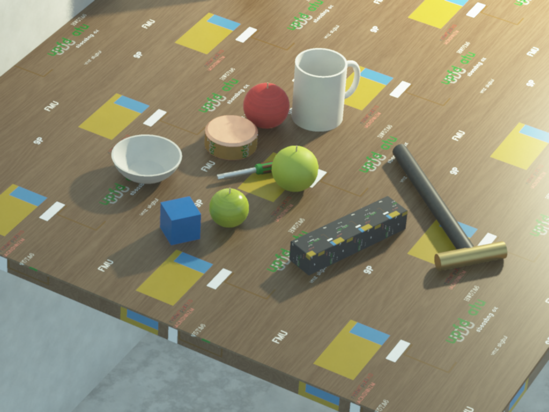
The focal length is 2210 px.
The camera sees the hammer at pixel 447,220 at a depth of 3.4 meters.
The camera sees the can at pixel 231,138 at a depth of 3.52 meters.
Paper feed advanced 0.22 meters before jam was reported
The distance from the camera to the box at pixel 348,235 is 3.34 meters.
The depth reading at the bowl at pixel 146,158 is 3.52 meters.
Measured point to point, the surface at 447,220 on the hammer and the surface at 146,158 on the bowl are 0.49 meters apart.
